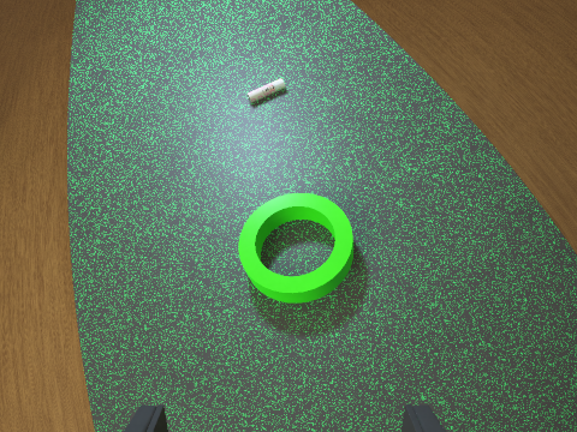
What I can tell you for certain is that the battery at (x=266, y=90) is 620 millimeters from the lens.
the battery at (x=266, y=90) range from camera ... 620 millimeters
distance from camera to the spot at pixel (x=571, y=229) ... 1255 millimeters
